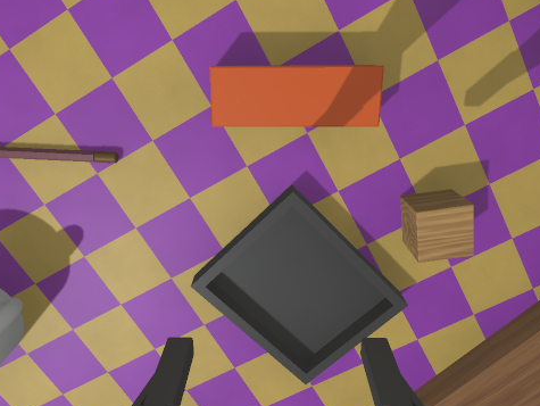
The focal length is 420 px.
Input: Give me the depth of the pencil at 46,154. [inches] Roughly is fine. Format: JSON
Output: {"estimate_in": 11}
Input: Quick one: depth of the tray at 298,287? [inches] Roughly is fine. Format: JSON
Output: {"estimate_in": 12}
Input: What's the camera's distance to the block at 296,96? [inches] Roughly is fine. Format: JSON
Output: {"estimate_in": 9}
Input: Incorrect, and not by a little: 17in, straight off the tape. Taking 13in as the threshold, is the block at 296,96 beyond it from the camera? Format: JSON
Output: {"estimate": true}
